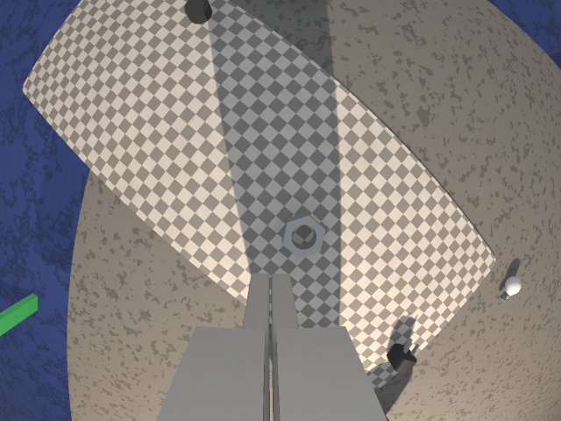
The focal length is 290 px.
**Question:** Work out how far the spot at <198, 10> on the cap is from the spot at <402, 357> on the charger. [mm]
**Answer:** I'd say 451 millimeters.

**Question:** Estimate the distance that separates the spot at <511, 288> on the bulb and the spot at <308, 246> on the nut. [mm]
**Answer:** About 306 millimeters, straight-line.

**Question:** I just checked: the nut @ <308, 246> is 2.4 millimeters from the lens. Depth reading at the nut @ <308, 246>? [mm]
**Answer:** Roughly 287 millimeters. The 2.4 millimeters figure must have the wrong number or unit.

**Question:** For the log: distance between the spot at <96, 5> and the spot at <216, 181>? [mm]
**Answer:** Straight line: 293 millimeters.

